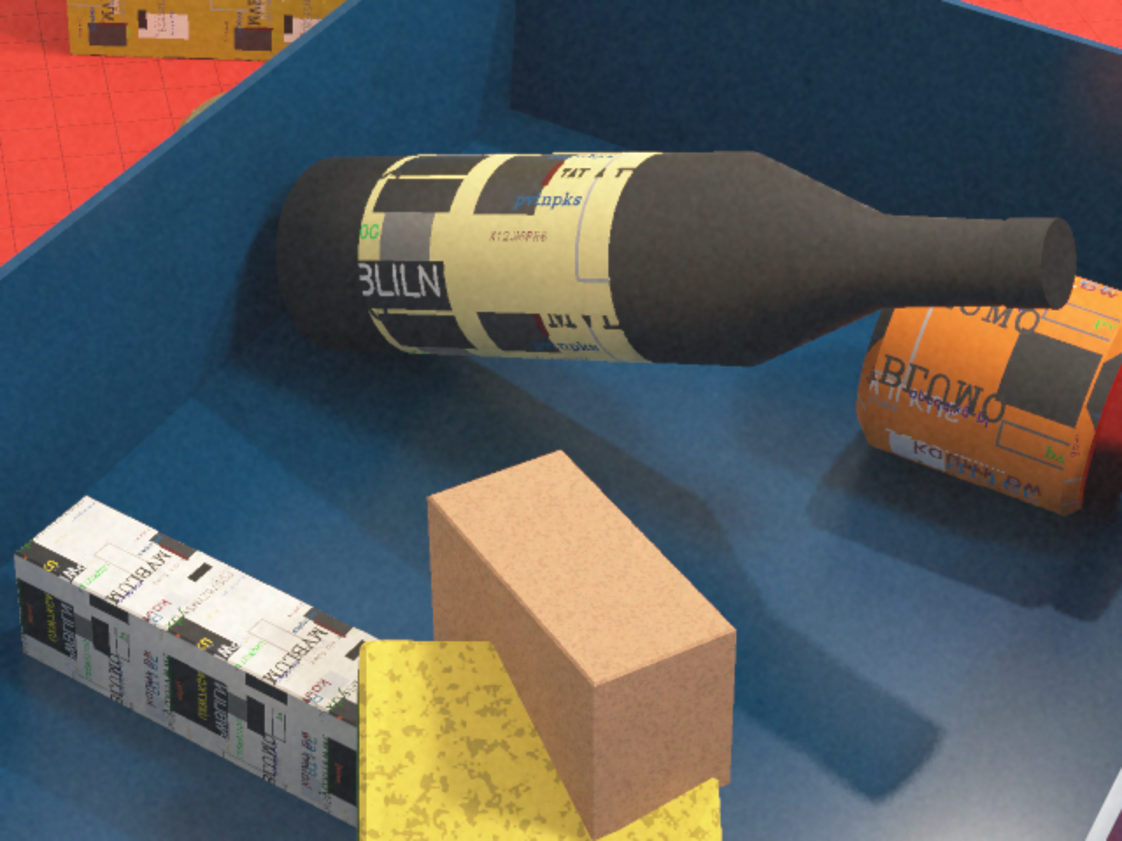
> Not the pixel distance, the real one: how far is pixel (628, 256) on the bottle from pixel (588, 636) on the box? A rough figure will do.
21 cm
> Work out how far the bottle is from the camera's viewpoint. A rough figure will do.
87 cm
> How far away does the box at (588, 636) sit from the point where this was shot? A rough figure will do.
71 cm
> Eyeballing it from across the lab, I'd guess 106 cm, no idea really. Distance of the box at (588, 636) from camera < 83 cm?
yes
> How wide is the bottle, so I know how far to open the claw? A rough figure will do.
7 cm
